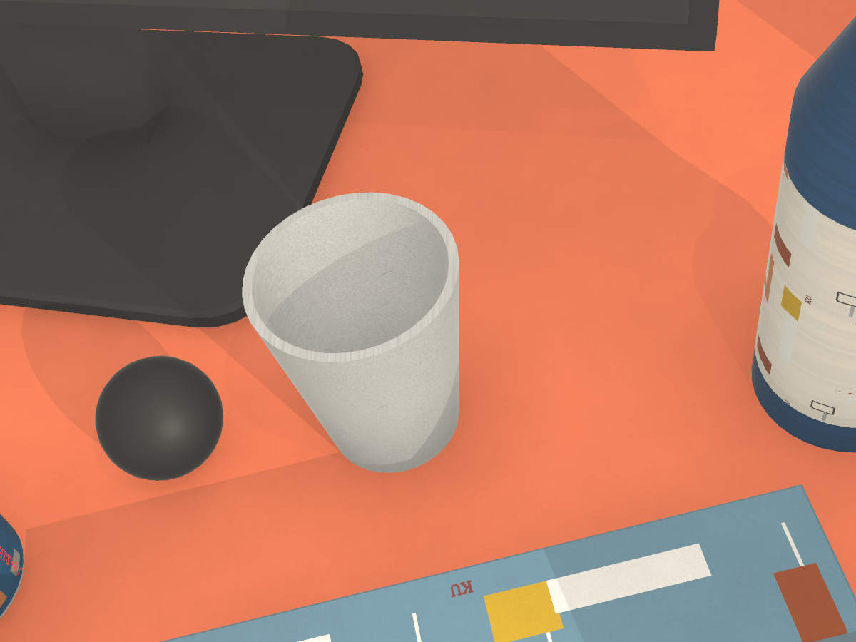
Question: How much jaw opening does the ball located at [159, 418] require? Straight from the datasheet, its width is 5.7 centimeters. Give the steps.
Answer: Real size = 5.7 cm (from the question)
No estimate is needed, so the answer is 5.7 cm.
